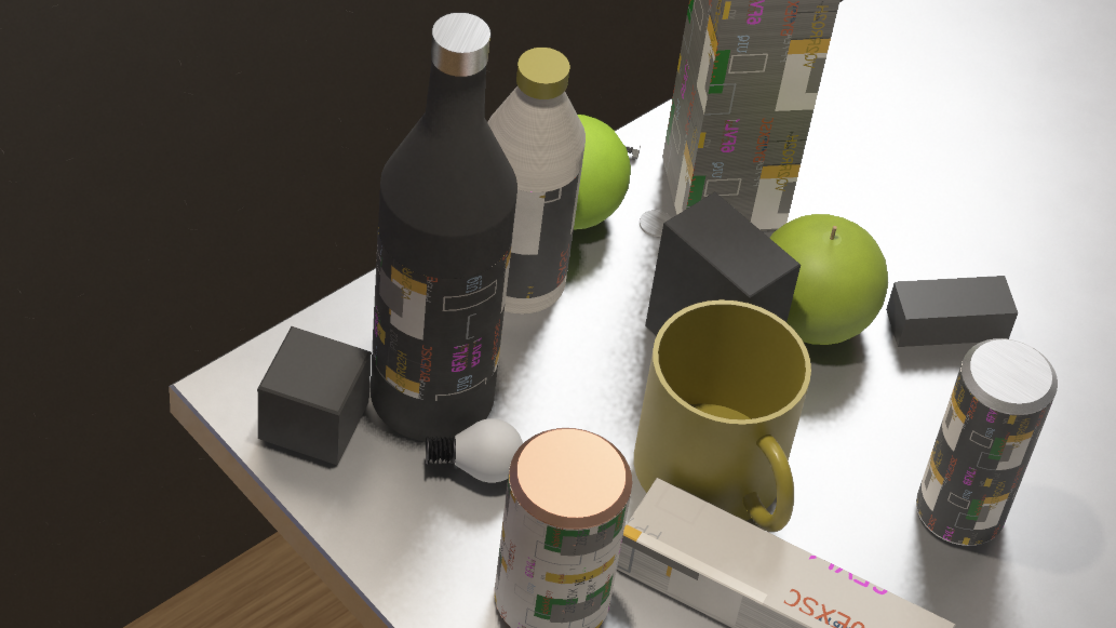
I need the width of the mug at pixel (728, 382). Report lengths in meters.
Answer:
Looks like 0.09 m.
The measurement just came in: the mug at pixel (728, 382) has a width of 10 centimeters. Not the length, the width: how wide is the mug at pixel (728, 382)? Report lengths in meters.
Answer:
0.1 m, as you mentioned.
